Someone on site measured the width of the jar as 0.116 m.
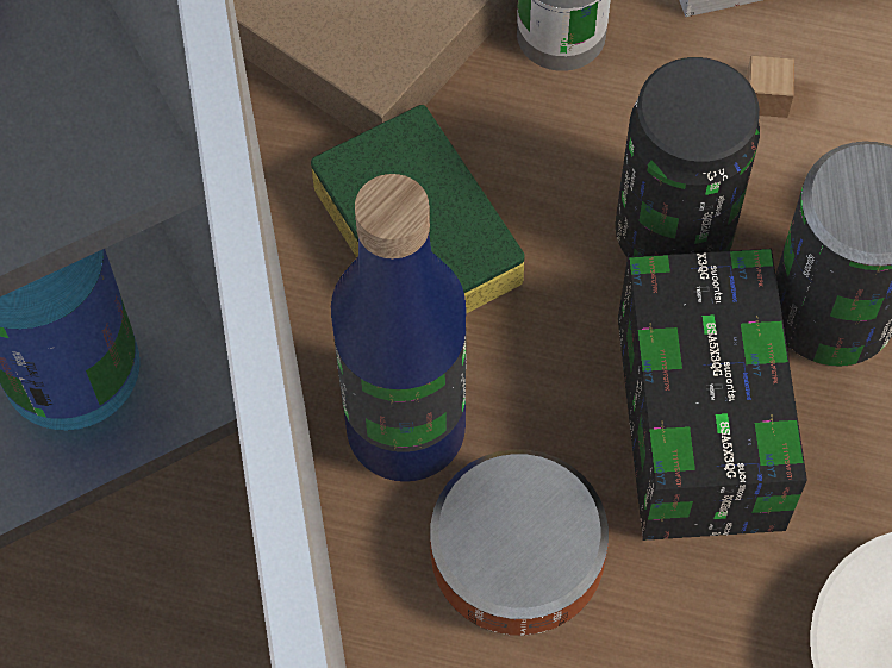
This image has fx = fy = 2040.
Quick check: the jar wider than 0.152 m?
no
